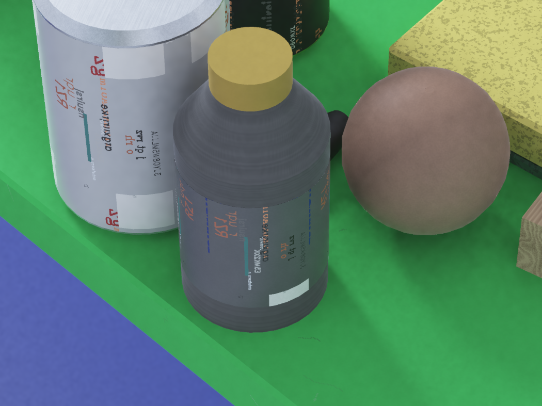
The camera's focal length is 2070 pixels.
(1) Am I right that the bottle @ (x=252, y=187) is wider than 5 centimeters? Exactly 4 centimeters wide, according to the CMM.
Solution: no
